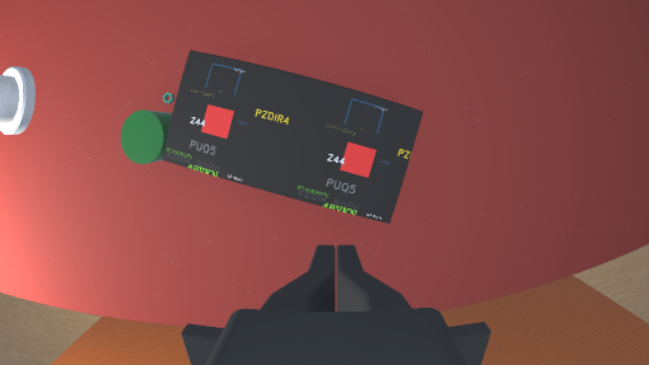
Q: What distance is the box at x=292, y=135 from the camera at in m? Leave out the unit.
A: 0.216
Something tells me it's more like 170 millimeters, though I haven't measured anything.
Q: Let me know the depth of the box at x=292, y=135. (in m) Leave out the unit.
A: 0.216
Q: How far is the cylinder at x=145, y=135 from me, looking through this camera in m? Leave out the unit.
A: 0.228
